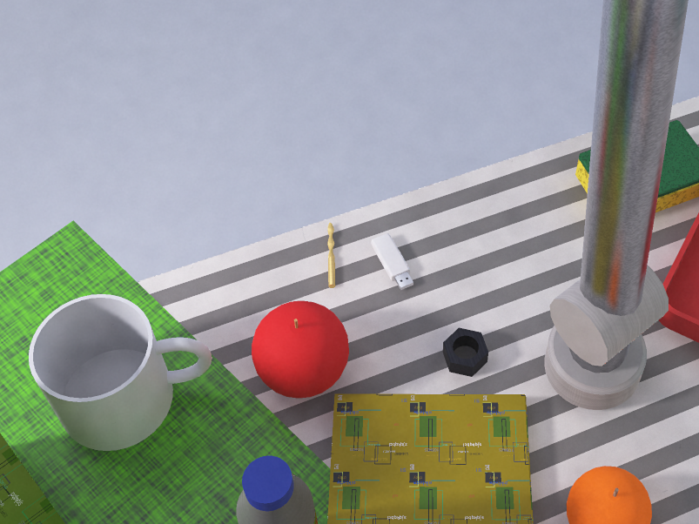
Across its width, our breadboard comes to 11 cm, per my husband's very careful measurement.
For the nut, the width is 3.6 cm.
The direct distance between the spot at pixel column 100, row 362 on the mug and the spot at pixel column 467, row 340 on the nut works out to 29.3 cm.
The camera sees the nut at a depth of 88.4 cm.
